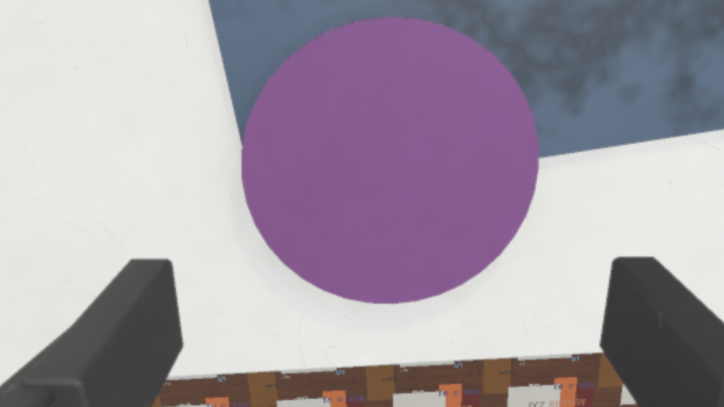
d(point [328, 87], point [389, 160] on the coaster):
32 mm.
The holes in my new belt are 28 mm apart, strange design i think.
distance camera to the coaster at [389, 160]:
193 mm.
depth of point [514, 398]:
1285 mm.
